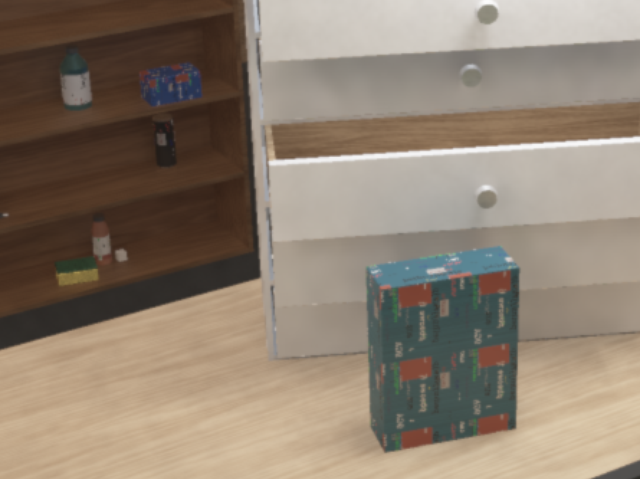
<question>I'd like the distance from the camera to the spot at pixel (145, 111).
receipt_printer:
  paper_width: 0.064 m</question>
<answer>3.67 m</answer>
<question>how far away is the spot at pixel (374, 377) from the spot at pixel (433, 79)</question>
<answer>0.37 m</answer>
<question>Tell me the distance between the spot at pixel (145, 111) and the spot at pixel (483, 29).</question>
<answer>2.06 m</answer>
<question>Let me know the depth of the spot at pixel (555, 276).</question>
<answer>1.89 m</answer>
